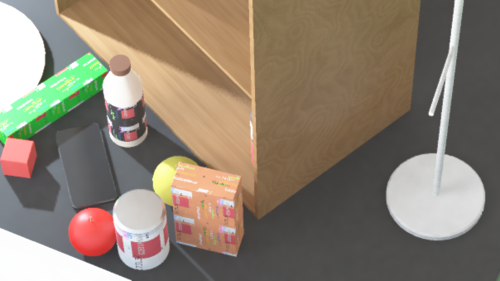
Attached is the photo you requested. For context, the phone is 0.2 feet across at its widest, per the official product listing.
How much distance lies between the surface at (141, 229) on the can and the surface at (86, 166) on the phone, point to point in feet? About 0.7 feet
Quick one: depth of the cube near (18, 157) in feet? About 8.2 feet
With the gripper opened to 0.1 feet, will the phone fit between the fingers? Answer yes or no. No
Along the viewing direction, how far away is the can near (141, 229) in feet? About 7.7 feet
